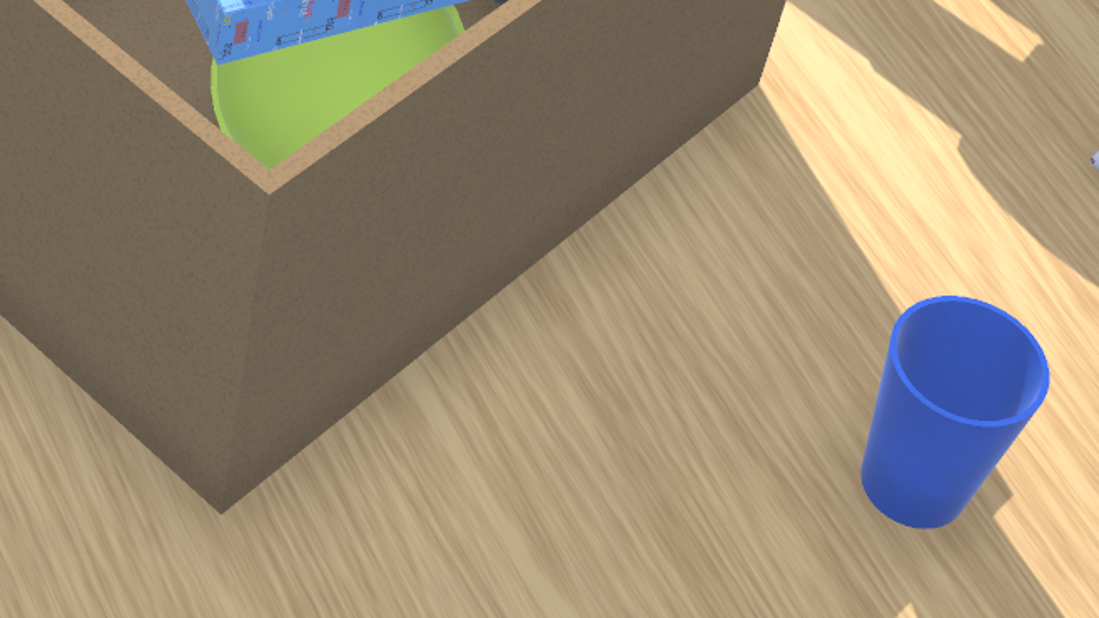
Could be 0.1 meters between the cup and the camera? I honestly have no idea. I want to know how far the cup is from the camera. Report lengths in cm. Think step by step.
Real size ~ 6.4 cm
Edge pixels: (878, 398), (1021, 430)
Size in the image = sqrt((1021 - 878)**2 + (430 - 398)**2) = 147 px
Focal length ~ 2710 px
Distance from the camera = focal length * real size / size in the image = 2710 * 6.4 / 147 = 118.0 cm
